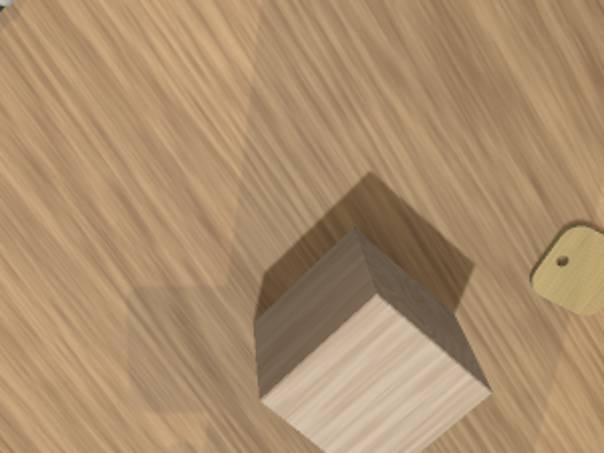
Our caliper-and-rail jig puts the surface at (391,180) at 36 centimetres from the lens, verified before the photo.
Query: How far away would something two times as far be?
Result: 72 centimetres
